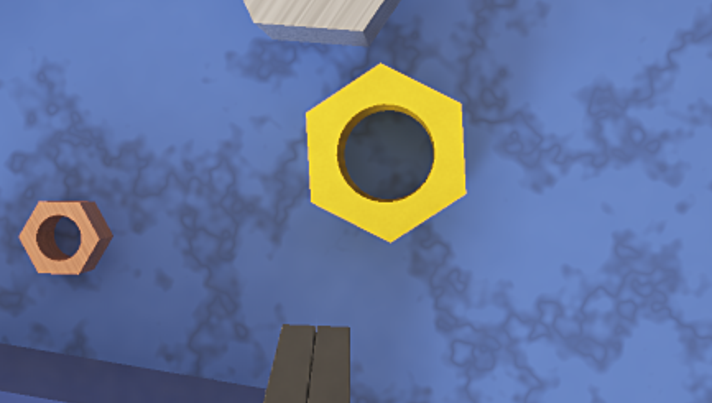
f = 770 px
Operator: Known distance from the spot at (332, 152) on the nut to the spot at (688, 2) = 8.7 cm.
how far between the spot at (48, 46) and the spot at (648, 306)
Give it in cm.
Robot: 15.2
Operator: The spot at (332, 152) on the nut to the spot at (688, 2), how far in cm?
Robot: 8.7
